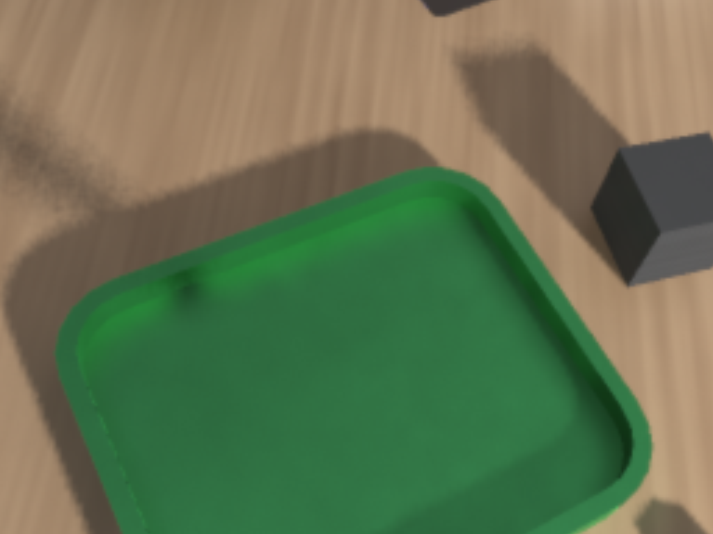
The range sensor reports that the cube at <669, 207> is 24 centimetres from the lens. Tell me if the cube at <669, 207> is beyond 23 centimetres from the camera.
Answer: yep
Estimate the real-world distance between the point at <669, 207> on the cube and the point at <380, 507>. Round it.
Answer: 11 centimetres
